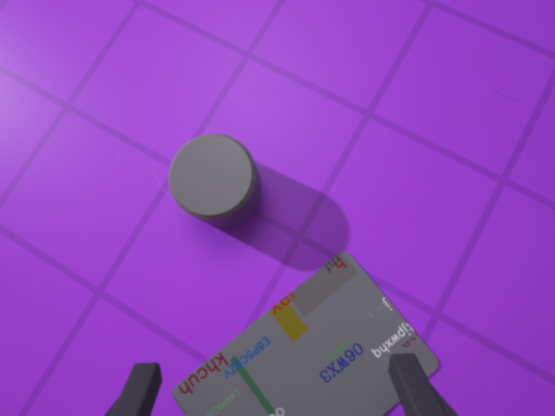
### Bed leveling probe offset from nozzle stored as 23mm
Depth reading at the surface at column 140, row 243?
~145mm

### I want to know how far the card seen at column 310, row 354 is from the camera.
~133mm

